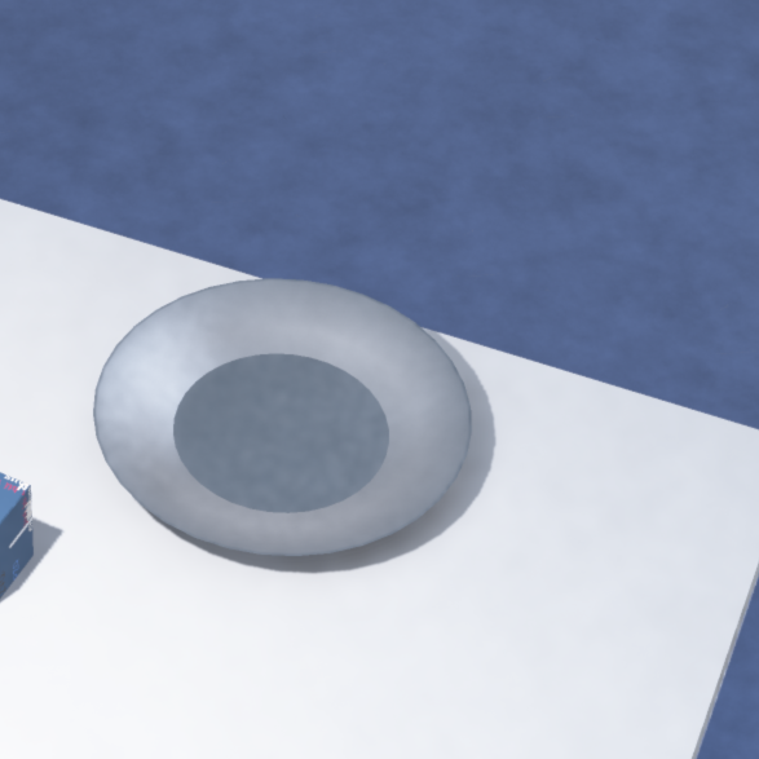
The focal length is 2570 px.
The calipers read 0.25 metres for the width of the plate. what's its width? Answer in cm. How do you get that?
Actual span ≈ 25.0 cm (as stated)
Answer: 25.0 cm
